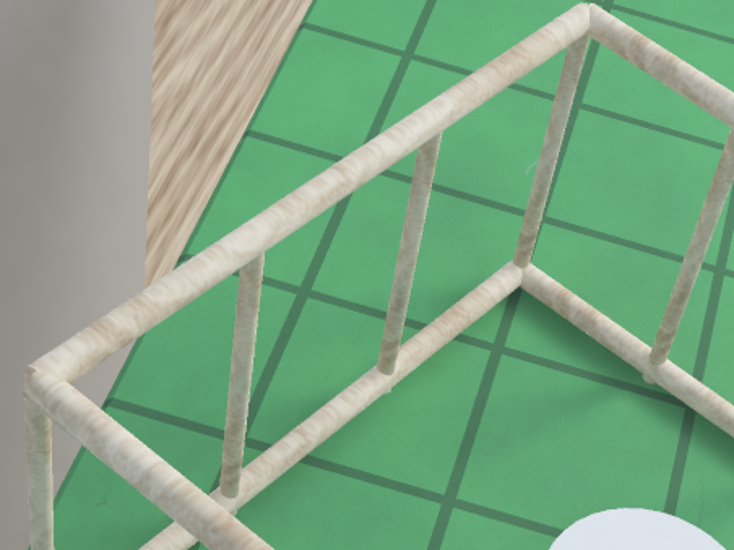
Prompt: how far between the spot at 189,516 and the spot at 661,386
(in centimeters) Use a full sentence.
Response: Between the spot at 189,516 and the spot at 661,386, the distance is 19.2 cm.

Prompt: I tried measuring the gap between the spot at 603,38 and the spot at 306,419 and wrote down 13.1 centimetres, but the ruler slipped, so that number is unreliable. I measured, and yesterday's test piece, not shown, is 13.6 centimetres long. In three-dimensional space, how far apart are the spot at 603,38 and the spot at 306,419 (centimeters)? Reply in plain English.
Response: Straight-line distance, the spot at 603,38 to the spot at 306,419: 11.9 cm.

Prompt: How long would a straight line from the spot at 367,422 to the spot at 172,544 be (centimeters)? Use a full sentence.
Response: In the real scene, the spot at 367,422 and the spot at 172,544 are separated by 6.5 cm, point to point.

